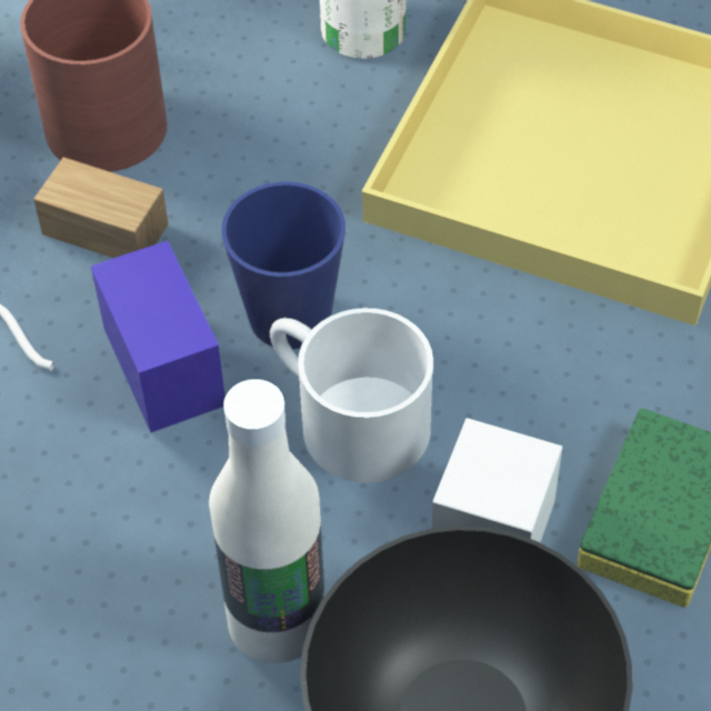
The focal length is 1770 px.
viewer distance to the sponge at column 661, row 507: 1.104 m
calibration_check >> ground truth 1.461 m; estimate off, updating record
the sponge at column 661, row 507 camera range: 1.461 m
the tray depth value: 1.742 m
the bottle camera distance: 1.252 m
